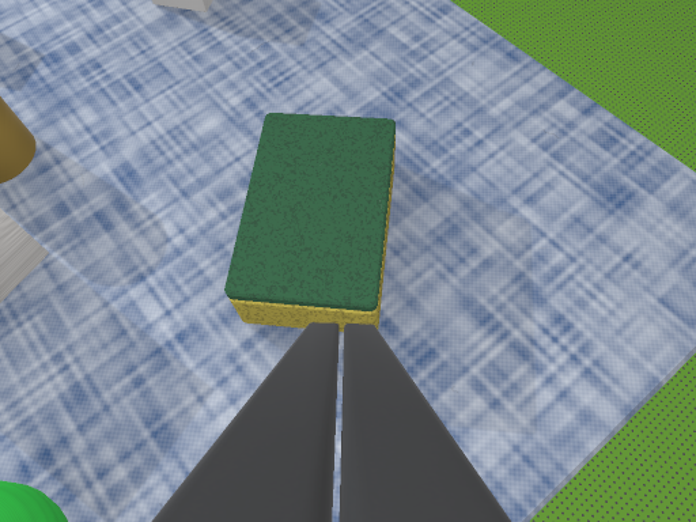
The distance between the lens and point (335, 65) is 334 mm.
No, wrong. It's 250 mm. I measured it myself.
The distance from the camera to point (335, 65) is 250 mm.
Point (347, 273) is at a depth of 175 mm.
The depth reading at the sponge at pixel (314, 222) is 184 mm.
